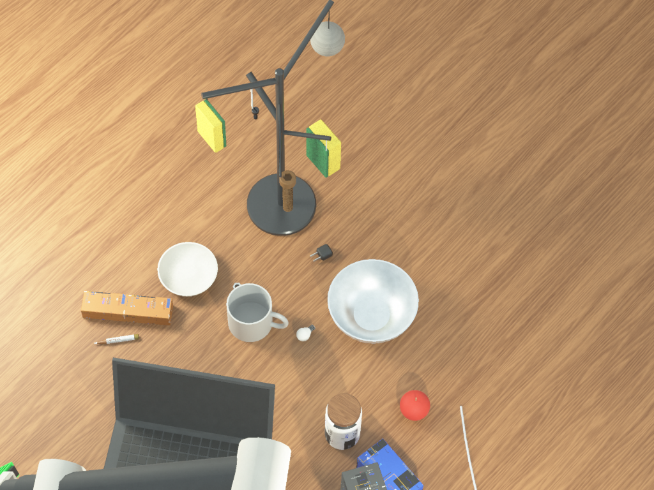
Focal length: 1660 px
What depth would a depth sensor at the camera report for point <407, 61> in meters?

3.67 metres

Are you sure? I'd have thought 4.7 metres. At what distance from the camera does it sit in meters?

3.67 metres

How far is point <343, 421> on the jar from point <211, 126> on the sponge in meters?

0.61 metres

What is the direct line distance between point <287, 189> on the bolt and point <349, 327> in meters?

0.4 metres

